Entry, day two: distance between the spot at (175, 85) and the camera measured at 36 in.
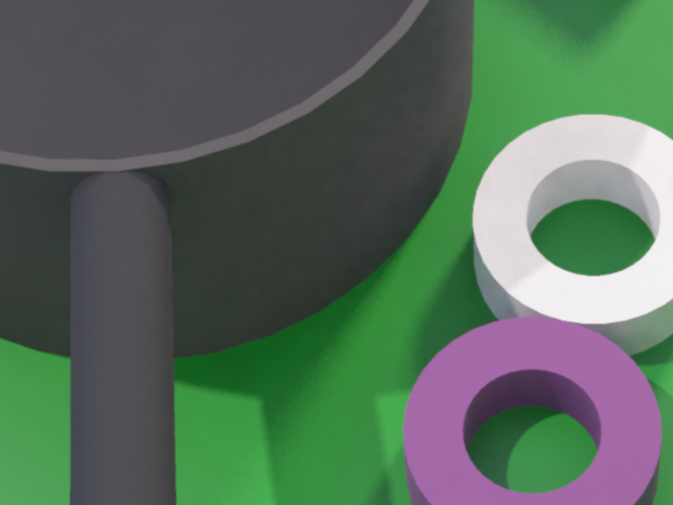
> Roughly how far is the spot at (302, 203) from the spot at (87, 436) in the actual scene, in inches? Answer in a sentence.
I get 4.1 in.
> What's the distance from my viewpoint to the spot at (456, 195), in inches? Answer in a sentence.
That's 35.4 in.
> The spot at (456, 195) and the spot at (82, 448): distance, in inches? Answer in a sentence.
It comes to 6.9 in.
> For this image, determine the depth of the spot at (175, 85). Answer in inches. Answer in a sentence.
It's 36 in, as stated.
